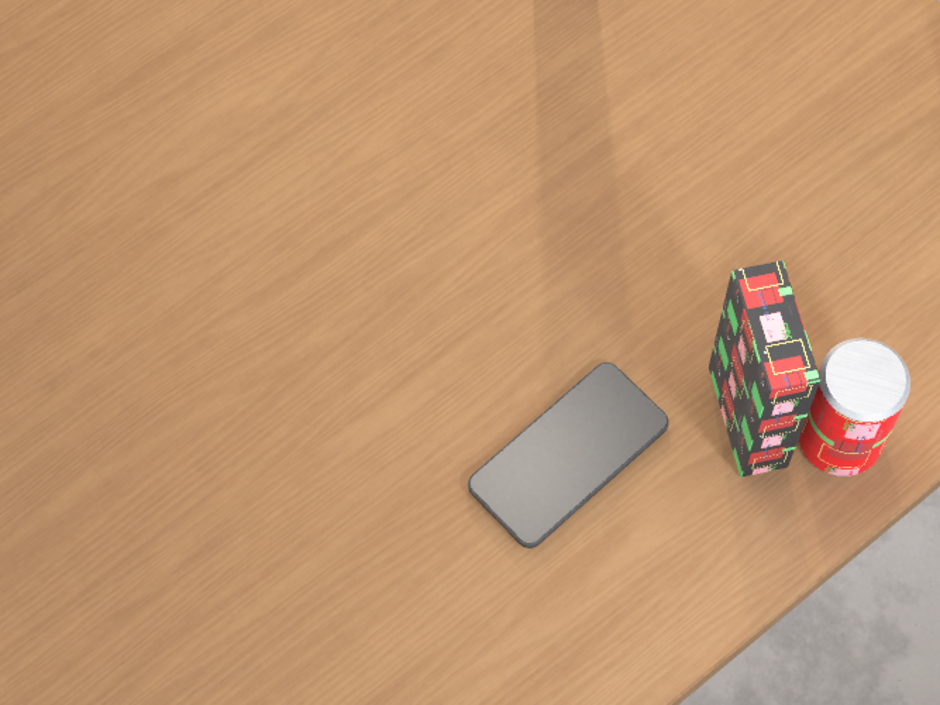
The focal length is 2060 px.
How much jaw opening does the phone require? 0.07 meters or so.
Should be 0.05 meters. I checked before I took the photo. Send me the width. 0.05 meters
